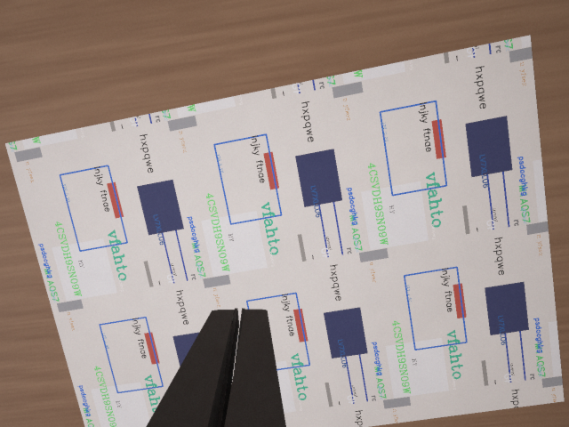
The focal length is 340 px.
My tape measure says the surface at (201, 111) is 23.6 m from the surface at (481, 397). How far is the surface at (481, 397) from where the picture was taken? 20.7 cm
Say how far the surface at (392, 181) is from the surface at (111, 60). 17.1 cm
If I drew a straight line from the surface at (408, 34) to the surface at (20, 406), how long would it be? 32.7 cm
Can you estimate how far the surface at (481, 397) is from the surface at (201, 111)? I think there's been a mix-up: it looks like 23.6 cm, not 23.6 m.
